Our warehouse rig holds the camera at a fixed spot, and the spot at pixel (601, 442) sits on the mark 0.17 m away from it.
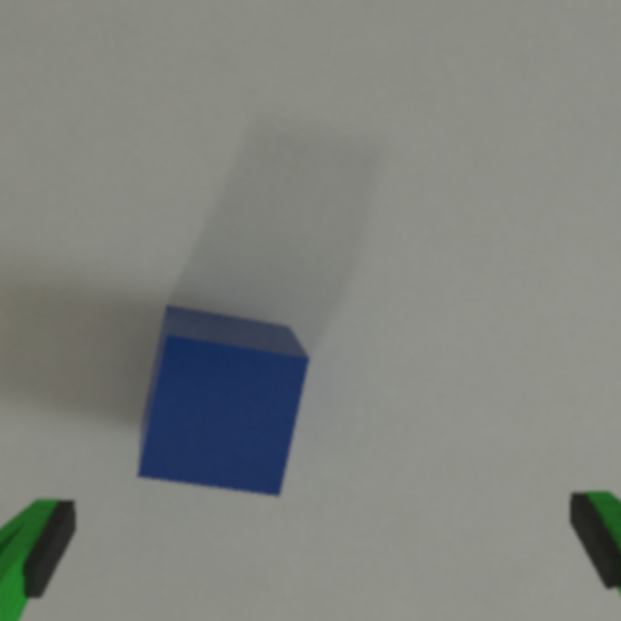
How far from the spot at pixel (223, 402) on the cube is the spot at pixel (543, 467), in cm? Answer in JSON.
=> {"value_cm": 6.6}
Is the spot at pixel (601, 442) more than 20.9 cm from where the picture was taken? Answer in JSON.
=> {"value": false}
